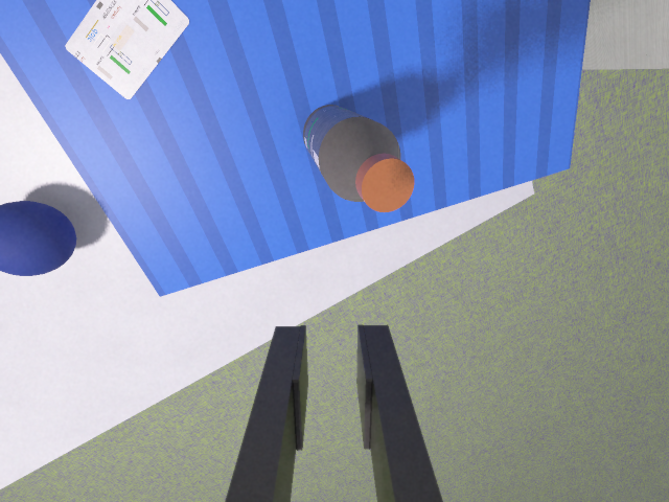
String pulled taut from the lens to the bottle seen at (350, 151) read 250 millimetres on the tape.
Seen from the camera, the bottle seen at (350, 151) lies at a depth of 250 millimetres.
